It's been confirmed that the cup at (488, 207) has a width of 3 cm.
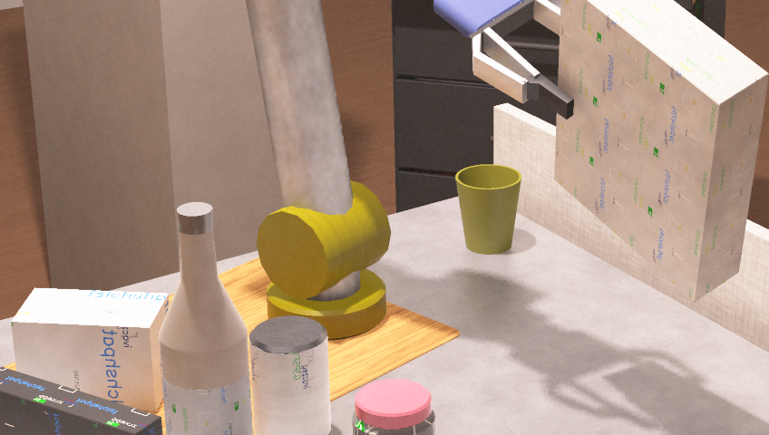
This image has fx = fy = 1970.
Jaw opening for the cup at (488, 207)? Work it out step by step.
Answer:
Actual size ≈ 3.0 cm (your figure)
Answer: 3.0 cm
